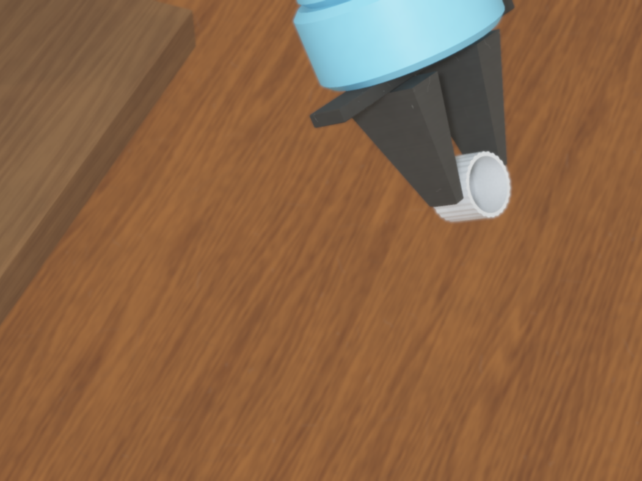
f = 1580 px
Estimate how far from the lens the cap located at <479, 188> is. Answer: ~67.3 centimeters
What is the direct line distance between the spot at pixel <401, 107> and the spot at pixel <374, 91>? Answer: ~1.5 centimeters
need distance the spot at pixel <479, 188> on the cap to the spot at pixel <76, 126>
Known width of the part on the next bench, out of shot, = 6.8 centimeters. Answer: ~24.5 centimeters
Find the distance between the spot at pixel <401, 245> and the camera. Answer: ~185.9 centimeters
